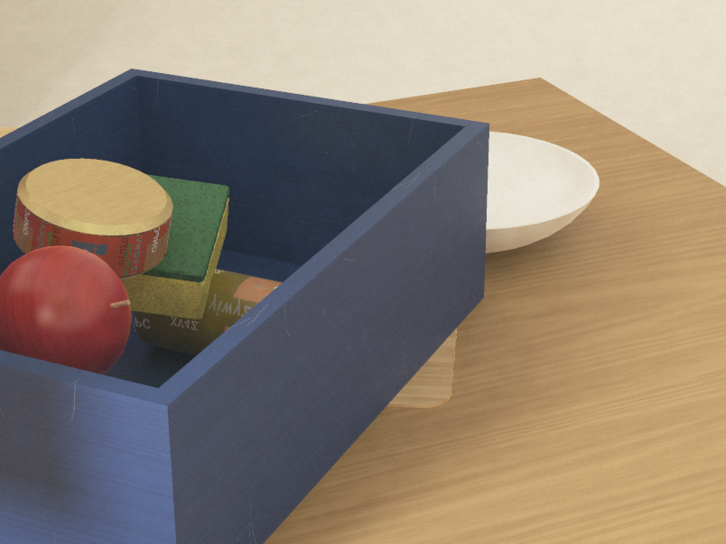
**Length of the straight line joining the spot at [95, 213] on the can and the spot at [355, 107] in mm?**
222 mm

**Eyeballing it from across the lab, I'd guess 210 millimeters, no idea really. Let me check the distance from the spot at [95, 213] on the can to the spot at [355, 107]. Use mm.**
Straight line: 222 mm.

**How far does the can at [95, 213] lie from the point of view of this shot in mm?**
Looks like 856 mm.

